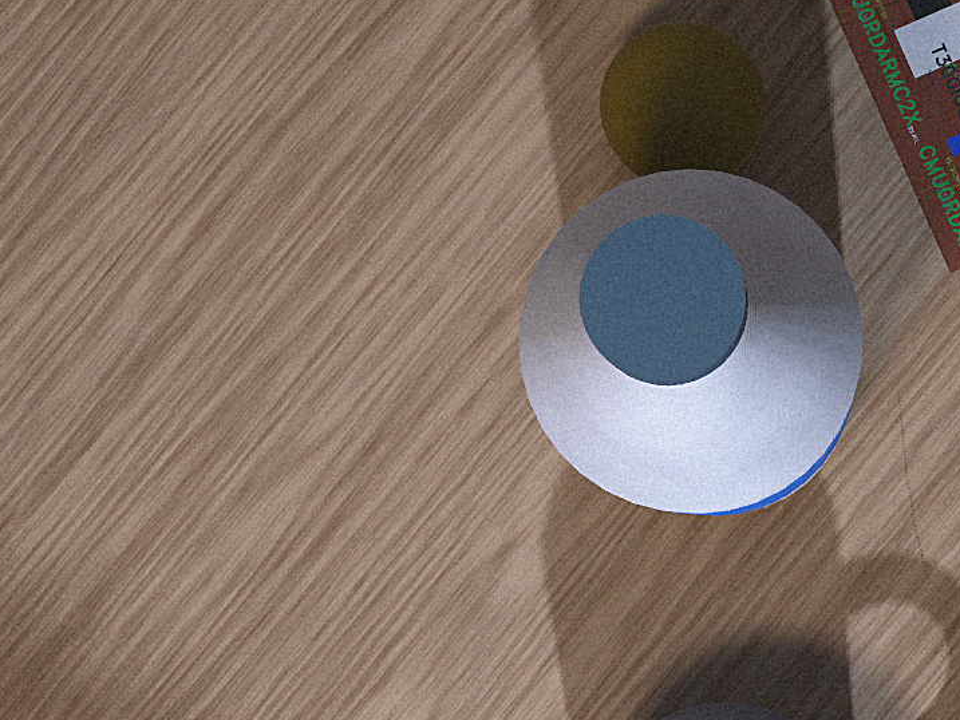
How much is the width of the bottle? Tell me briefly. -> roughly 7.4 centimeters
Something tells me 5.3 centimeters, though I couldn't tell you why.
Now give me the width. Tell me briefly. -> About 7.4 centimeters.
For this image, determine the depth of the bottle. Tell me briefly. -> Around 50.6 centimeters.
